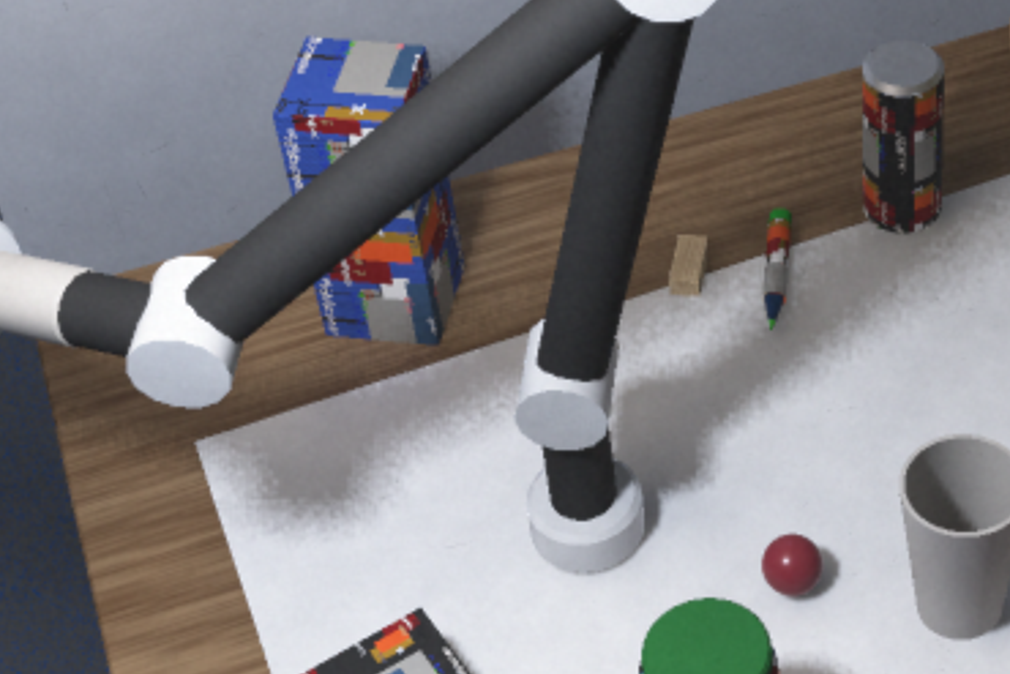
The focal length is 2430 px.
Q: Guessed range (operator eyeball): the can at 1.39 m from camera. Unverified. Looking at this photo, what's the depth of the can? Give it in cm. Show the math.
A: Real size ~ 5.1 cm
Endpoints: (863, 137), (943, 137)
Apparent size = 943 - 863 = 80 px
Depth = focal length * real size / apparent size = 2430 * 5.1 / 80 = 154.9 cm
